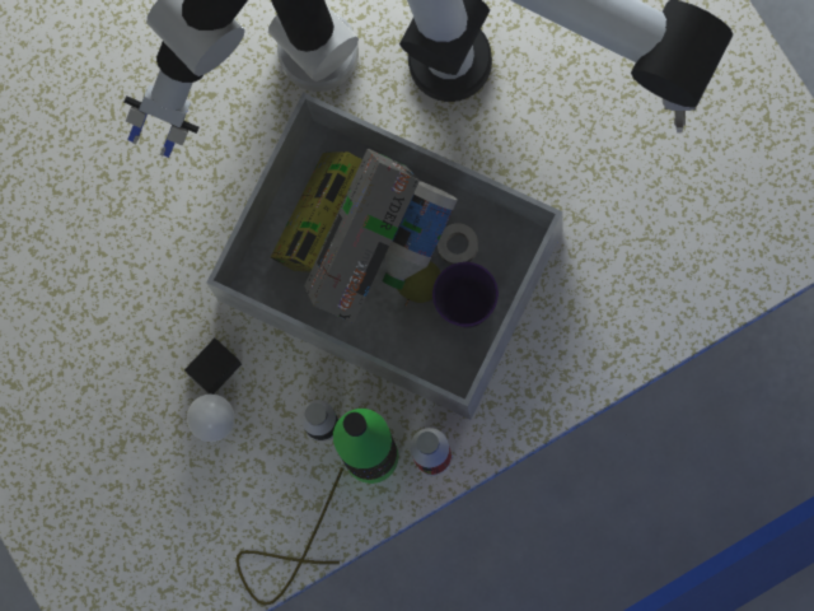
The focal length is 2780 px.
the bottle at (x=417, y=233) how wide 0.06 metres
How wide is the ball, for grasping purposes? 0.07 metres
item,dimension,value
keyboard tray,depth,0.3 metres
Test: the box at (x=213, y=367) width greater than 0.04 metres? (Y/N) Y
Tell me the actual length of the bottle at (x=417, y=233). 0.15 metres
